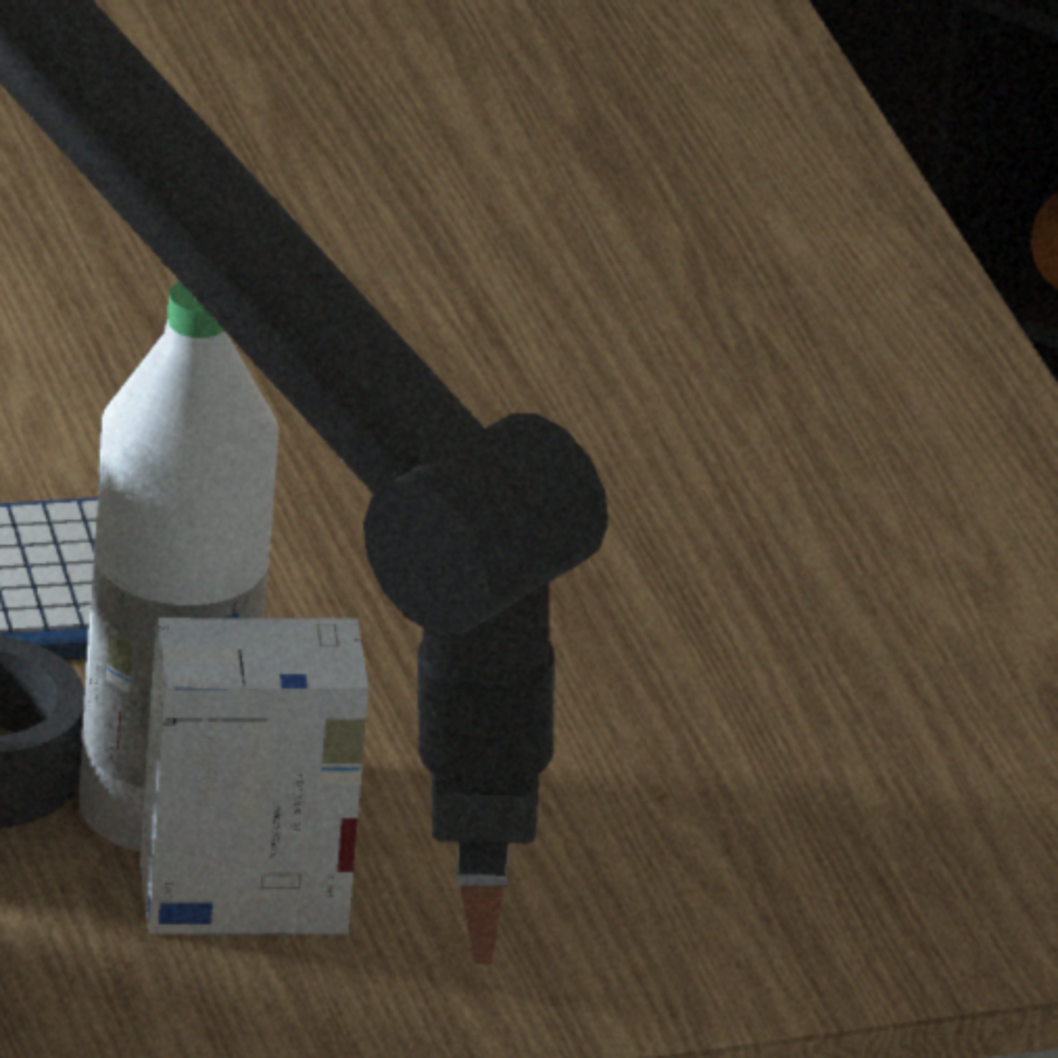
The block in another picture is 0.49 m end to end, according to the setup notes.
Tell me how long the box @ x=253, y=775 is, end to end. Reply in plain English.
The true length of the box @ x=253, y=775, not its pixel size, is 0.16 m.
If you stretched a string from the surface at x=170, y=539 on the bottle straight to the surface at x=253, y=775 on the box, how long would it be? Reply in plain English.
A straight line from the surface at x=170, y=539 on the bottle to the surface at x=253, y=775 on the box would be 0.12 m long.
